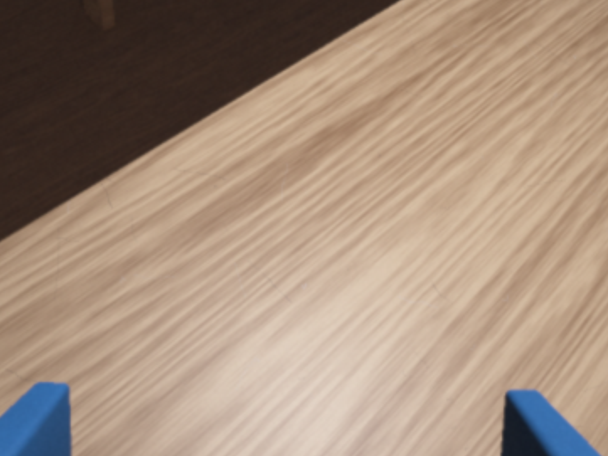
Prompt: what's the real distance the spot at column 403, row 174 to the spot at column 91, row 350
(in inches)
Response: About 7.8 inches

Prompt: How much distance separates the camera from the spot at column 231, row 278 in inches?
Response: About 13.4 inches

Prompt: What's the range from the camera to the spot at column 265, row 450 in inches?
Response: About 11.7 inches

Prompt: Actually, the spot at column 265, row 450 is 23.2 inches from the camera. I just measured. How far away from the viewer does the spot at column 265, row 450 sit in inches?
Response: 23.2 inches

